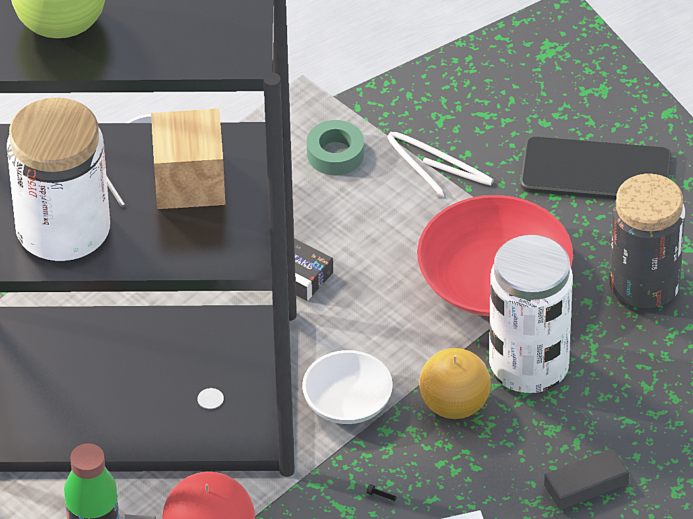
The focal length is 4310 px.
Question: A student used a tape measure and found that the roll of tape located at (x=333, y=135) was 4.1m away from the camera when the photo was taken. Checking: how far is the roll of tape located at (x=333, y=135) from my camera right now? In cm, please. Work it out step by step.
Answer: Distance = 410.0 cm (from the question)
No estimate is needed, so the answer is 410.0 cm.
